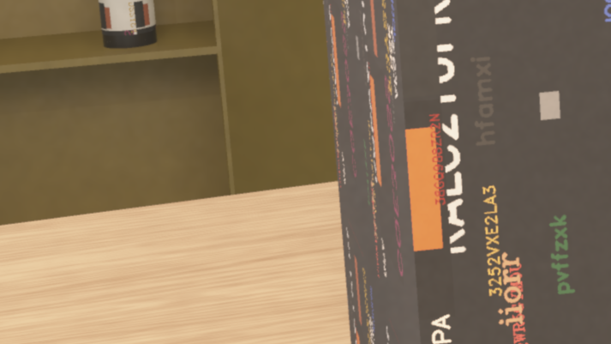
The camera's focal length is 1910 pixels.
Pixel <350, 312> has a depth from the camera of 505 millimetres.
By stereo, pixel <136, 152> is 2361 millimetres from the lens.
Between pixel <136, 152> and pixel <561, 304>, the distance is 2027 millimetres.
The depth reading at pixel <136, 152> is 2361 millimetres.
